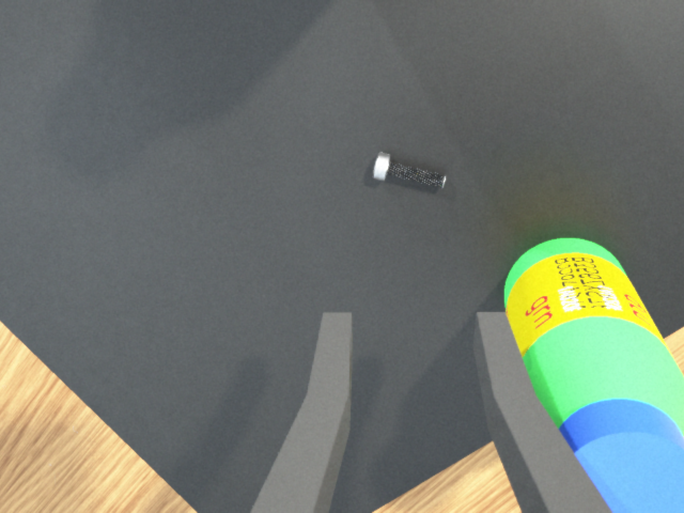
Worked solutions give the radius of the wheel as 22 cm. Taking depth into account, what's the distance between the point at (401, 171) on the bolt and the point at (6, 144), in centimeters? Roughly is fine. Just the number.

15

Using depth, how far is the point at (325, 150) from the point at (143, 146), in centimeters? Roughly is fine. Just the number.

7

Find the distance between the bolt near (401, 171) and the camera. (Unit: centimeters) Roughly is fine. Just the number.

23

